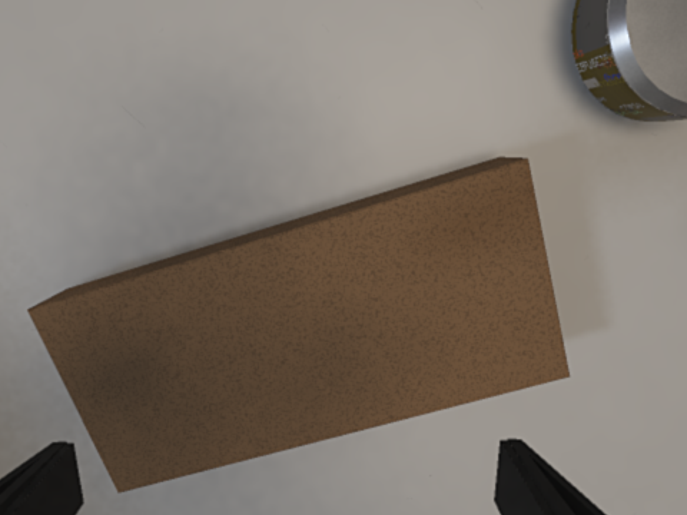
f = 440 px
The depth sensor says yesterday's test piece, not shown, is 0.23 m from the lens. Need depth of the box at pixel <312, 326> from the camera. approx. 0.2 m
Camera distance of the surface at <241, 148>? approx. 0.21 m
